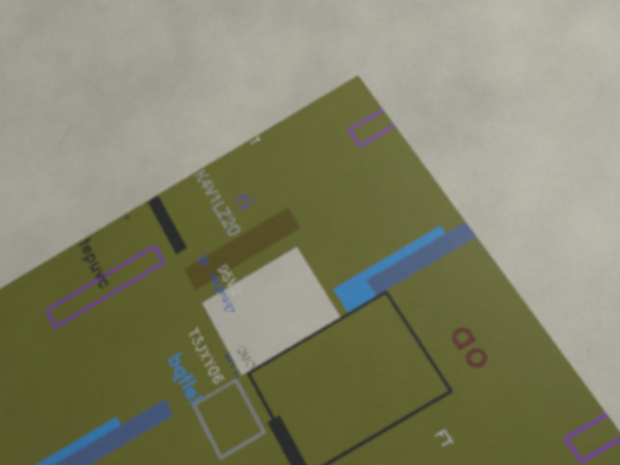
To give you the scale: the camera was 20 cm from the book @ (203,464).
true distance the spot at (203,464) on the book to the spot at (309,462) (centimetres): 3.1
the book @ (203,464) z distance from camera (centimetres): 20
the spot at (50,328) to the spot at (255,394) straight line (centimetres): 7.2
